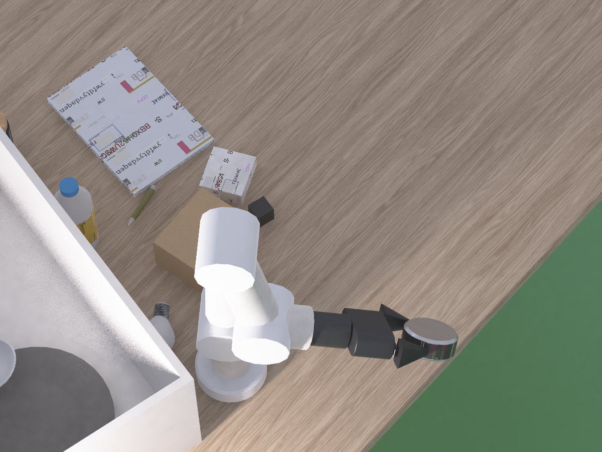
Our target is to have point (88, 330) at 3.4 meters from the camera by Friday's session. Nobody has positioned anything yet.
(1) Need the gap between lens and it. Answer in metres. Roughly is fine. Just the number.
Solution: 3.5
